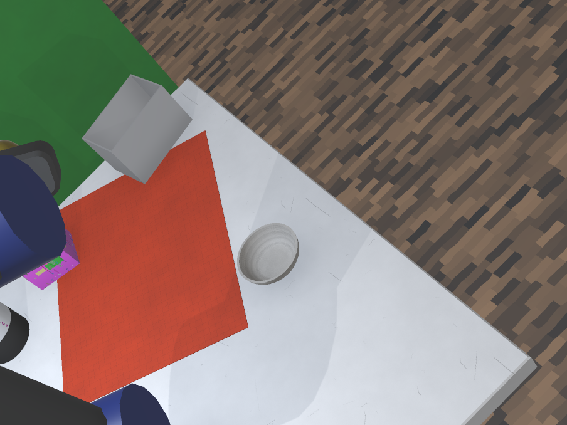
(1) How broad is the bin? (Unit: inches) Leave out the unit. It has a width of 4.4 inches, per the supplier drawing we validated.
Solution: 4.4
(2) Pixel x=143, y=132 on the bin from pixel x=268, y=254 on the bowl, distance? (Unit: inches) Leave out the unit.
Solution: 11.3
